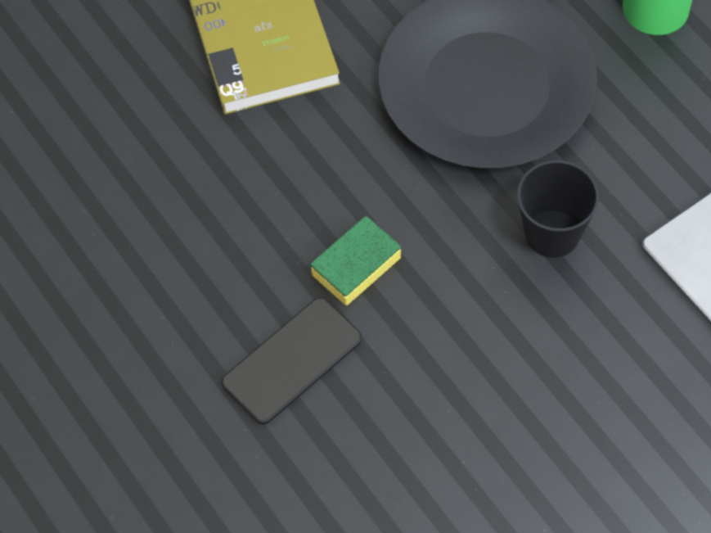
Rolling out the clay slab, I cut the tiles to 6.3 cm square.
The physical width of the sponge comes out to 6 cm.
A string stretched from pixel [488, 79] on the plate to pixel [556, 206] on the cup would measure 19 cm.
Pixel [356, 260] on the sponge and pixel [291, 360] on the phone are 13 cm apart.
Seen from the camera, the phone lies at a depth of 180 cm.
